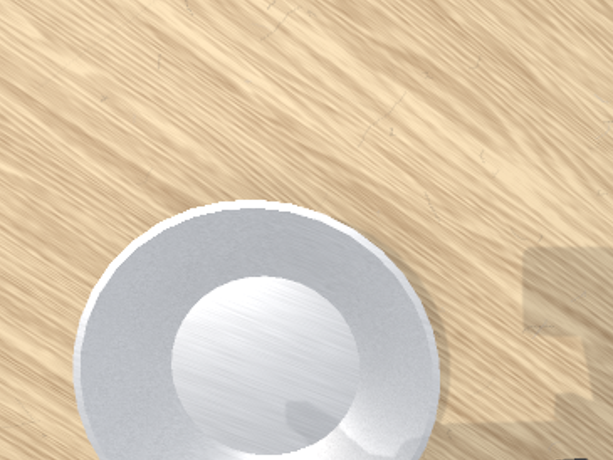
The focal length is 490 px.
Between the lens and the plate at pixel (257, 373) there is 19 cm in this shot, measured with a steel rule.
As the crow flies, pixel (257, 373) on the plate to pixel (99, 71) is 12.4 cm.
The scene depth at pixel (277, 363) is 18.9 cm.
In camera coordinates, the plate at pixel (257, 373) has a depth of 19 cm.
